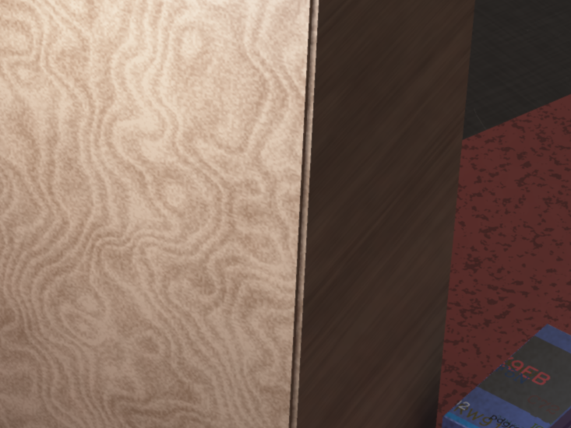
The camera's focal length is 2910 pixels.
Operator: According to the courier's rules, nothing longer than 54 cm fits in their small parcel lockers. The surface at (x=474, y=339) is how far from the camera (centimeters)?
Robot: ~212 cm.
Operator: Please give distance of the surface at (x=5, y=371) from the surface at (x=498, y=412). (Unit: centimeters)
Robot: ~33 cm.
